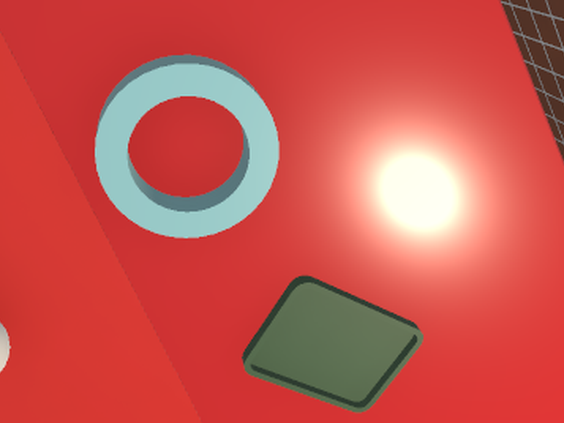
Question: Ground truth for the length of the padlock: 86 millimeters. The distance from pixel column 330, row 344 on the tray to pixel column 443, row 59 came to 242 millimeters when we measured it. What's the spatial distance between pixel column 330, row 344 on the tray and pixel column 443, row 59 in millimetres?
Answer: 242 millimeters

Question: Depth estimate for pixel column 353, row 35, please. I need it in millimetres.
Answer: about 432 millimeters

